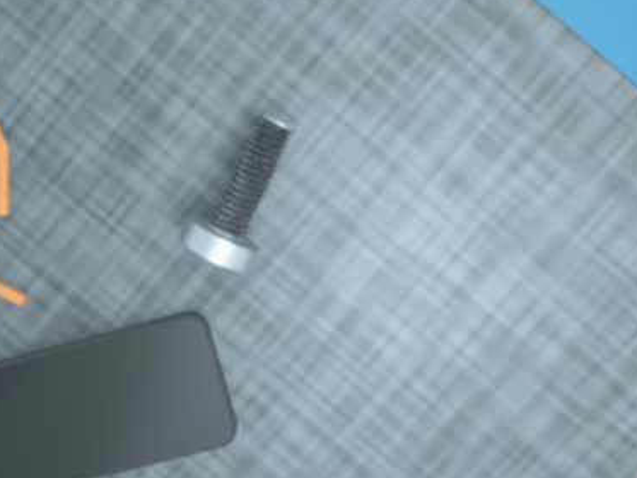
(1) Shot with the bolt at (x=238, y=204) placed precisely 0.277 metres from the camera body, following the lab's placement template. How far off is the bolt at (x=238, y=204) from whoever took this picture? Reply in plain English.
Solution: No need to estimate: it's 0.277 metres.
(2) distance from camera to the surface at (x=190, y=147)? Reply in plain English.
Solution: The camera is 0.292 metres from the surface at (x=190, y=147).
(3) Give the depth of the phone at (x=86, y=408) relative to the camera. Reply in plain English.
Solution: 0.301 metres.
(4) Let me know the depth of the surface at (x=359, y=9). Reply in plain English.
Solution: 0.286 metres from the camera.
